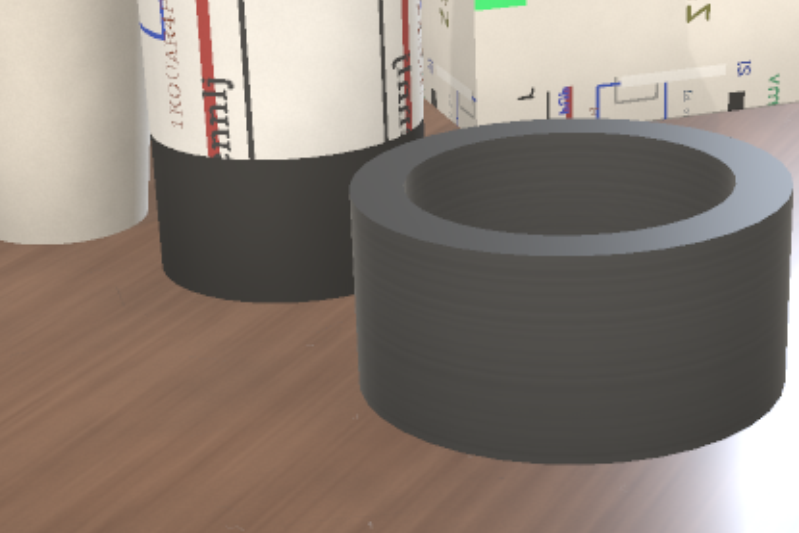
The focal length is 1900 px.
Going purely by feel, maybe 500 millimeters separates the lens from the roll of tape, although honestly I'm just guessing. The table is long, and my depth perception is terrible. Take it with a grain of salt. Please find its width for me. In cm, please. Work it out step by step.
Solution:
Depth: about 42.7 cm
Edge pixels: (355, 291), (788, 291)
Apparent span = 788 - 355 = 433 px
Physical span = depth * apparent span / focal length = 42.7 * 433 / 1900 = 9.7 cm
